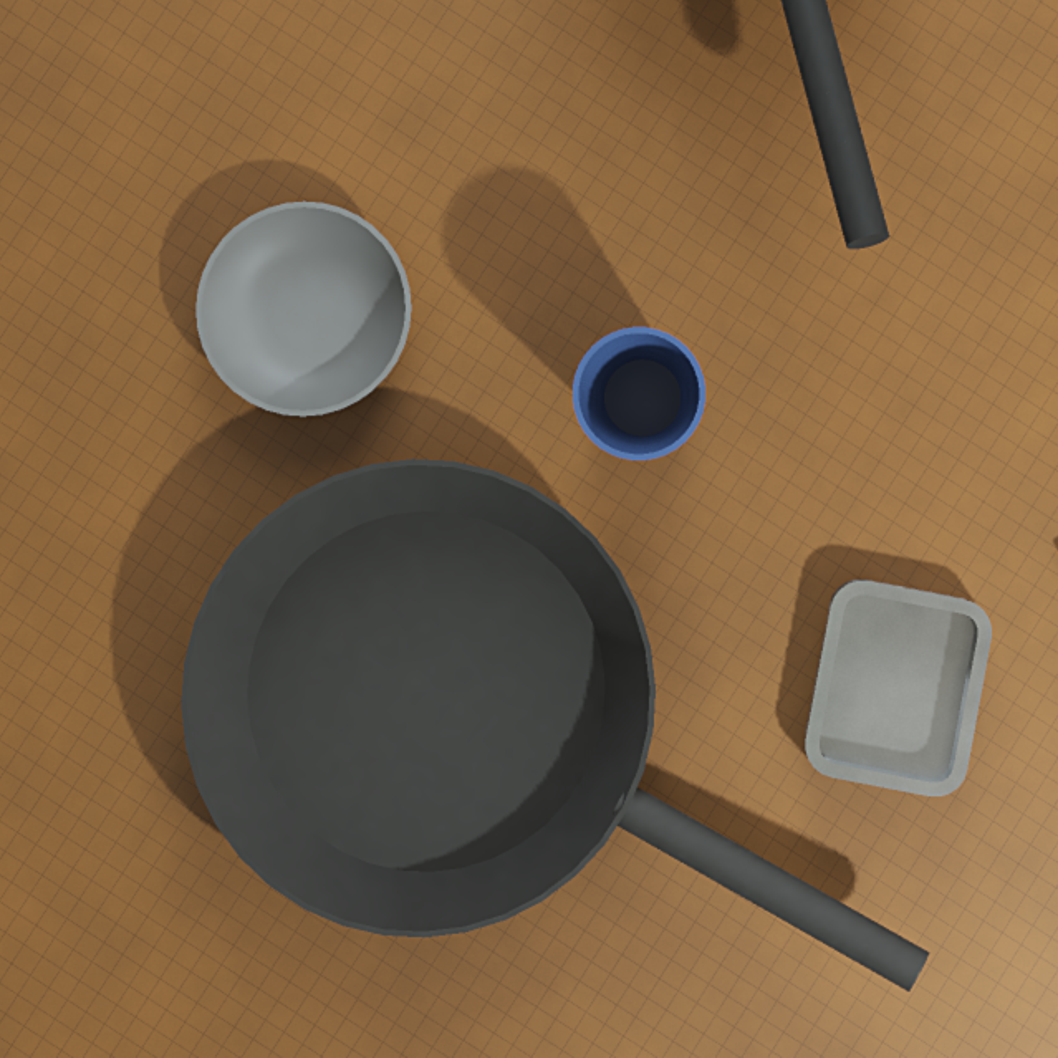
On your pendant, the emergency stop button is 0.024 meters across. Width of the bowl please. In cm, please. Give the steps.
Distance ≈ 151.6 cm
Opposite edges: (196, 308), (409, 308)
Apparent size = 409 - 196 = 213 px
Focal length ≈ 2920 px
Physical size = distance × apparent size / focal length = 151.6 × 213 / 2920 = 11.1 cm
